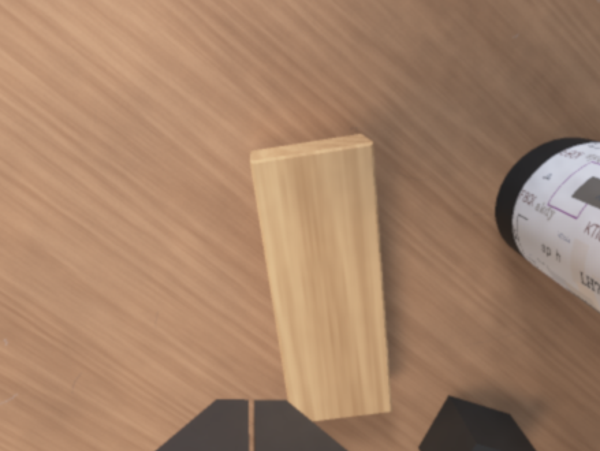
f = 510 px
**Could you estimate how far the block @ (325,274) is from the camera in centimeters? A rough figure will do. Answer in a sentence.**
Seen from the camera, the block @ (325,274) lies at a depth of 18 cm.

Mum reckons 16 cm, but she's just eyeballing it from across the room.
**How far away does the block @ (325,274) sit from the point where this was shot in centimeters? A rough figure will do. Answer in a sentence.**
The z-distance from the camera to the block @ (325,274) is 18 cm.

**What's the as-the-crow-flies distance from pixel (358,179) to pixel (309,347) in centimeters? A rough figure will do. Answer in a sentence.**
Pixel (358,179) and pixel (309,347) are 7 cm apart.

